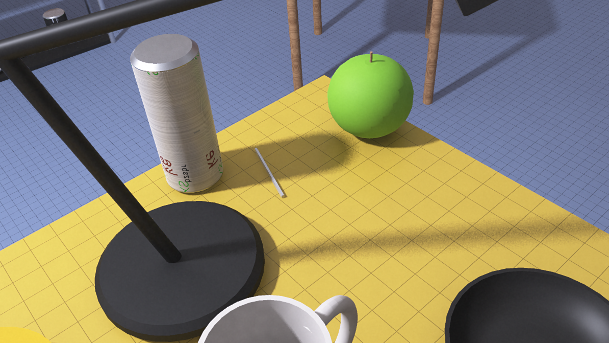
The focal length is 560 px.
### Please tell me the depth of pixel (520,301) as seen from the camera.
Approximately 0.39 metres.

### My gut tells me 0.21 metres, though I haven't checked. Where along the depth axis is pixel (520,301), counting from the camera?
I'd say 0.39 metres.

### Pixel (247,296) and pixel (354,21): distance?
Looks like 1.75 metres.

